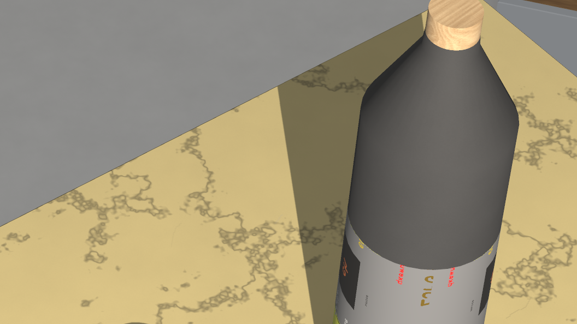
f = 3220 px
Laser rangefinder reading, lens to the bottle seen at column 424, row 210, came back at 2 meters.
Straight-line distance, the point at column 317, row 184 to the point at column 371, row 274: 0.3 meters.
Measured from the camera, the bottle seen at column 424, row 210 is 2 meters away.
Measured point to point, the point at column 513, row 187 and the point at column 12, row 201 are 1.5 meters apart.
